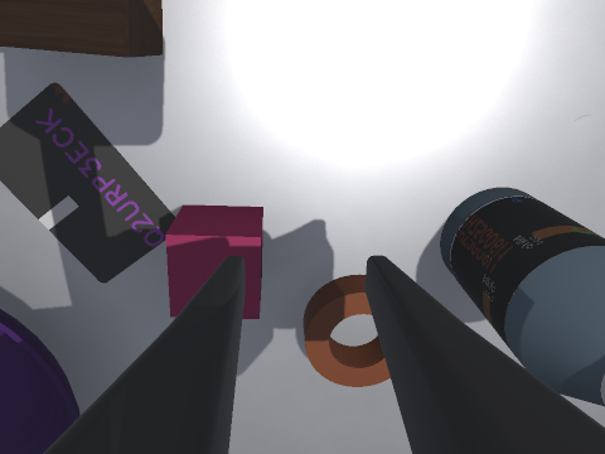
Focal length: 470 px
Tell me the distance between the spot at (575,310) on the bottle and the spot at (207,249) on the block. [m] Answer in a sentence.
Measured point to point, the spot at (575,310) on the bottle and the spot at (207,249) on the block are 0.133m apart.
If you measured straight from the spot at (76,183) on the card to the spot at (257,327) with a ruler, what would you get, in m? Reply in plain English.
Straight-line distance, the spot at (76,183) on the card to the spot at (257,327): 0.117m.
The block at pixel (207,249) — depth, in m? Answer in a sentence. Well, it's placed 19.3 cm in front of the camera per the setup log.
The z-distance from the camera to the block at pixel (207,249) is 0.193m.
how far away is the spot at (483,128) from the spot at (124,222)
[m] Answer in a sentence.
Taking depth into account, the spot at (124,222) and the spot at (483,128) are 0.176m apart.
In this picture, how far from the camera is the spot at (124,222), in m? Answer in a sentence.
The camera sees the spot at (124,222) at a depth of 0.227m.
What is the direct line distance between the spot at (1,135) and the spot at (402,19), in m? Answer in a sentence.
The 3D distance between the spot at (1,135) and the spot at (402,19) comes to 0.185m.
